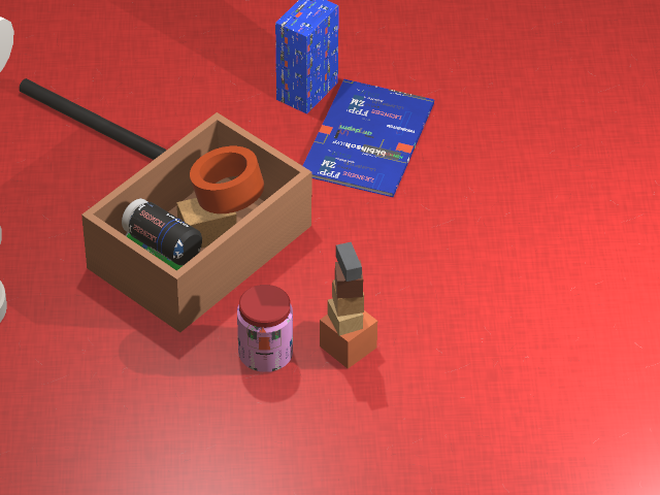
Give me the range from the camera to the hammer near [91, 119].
4 m
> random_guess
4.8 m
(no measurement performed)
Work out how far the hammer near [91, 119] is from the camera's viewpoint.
4 m
